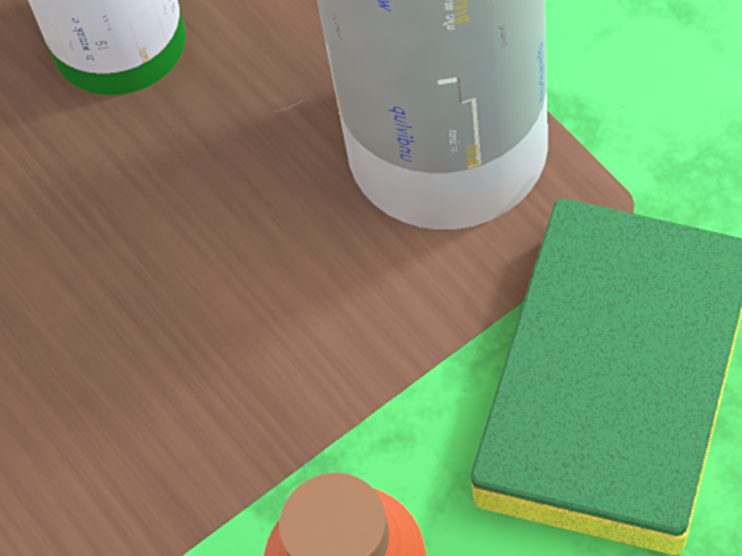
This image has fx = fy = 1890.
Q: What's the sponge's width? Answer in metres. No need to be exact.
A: Around 0.07 m.
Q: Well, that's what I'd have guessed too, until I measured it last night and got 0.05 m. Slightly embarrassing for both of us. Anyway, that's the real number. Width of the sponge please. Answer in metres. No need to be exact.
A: 0.05 m.
